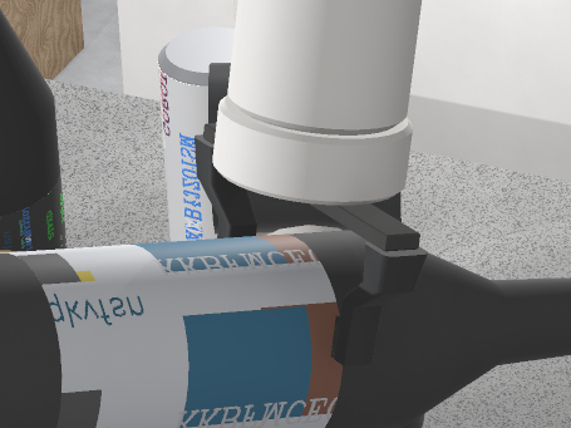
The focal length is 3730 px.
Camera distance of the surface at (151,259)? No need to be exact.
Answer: Around 1.3m.
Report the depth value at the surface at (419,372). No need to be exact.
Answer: Around 1.3m.
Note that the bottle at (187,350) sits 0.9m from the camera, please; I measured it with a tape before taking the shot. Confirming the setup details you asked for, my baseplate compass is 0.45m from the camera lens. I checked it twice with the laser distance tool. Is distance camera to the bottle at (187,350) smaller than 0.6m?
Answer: No.
